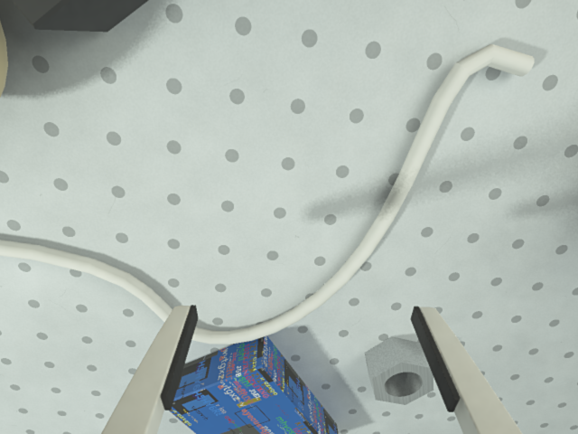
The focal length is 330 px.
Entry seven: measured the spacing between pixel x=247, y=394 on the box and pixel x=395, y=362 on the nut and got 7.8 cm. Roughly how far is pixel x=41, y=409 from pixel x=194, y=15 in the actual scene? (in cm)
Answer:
approximately 24.3 cm
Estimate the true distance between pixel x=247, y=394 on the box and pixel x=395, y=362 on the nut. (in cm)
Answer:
7.8 cm
